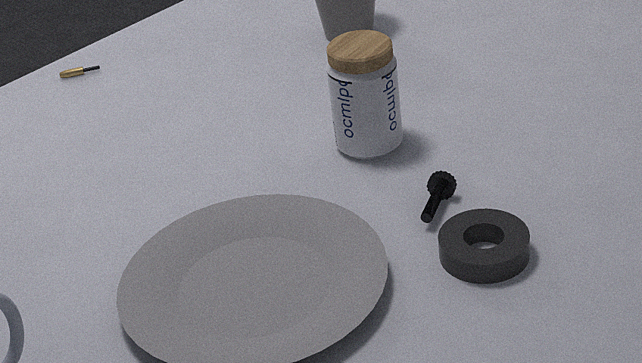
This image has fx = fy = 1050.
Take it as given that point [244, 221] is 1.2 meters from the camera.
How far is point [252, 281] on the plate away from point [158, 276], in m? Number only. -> 0.103
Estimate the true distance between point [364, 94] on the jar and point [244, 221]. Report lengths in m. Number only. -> 0.206
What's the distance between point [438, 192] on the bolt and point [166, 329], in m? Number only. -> 0.345
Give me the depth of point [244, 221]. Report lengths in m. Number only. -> 1.2
